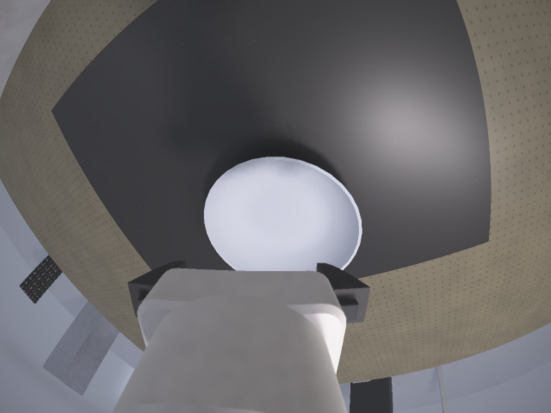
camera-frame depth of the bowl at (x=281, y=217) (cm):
30.6
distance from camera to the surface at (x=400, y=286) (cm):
34.1
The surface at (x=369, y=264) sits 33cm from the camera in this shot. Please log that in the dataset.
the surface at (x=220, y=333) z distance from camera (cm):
6.2
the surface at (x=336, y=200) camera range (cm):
27.2
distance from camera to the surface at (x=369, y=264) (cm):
33
